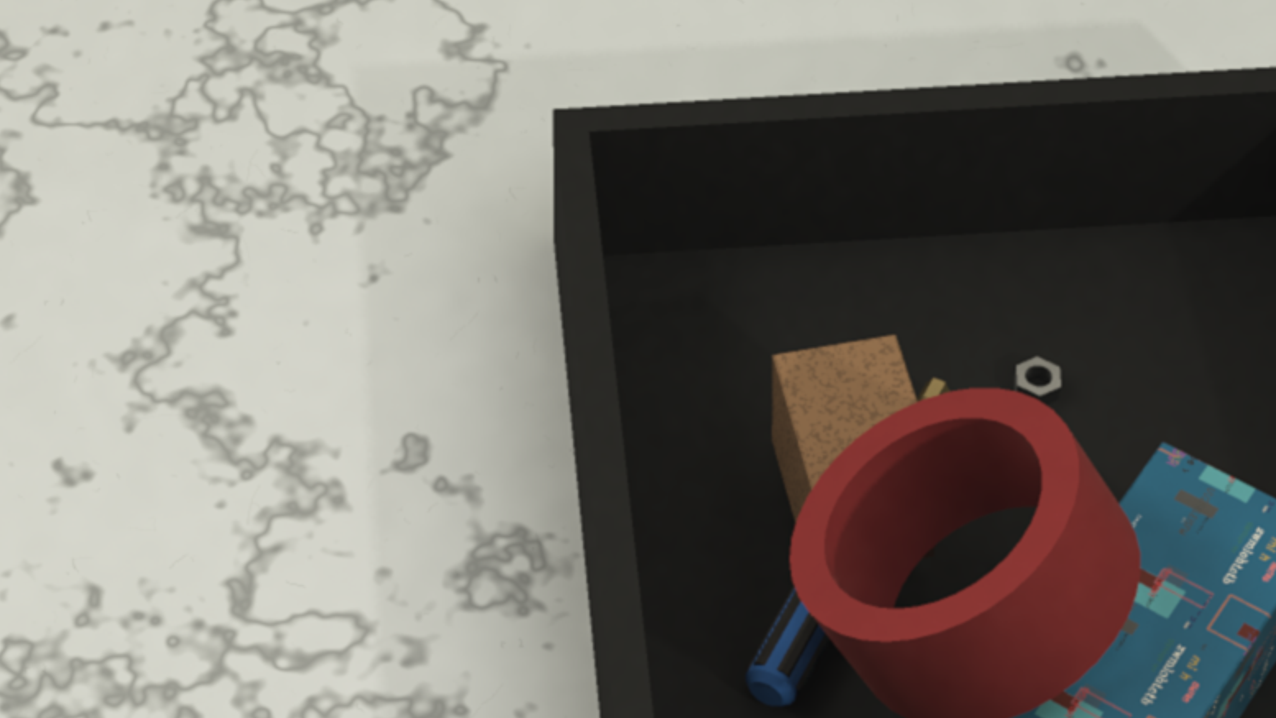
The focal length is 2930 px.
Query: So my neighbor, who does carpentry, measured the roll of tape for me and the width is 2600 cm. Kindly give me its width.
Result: I think there's been a mix-up: it looks like 9.7 cm, not 2600 cm.
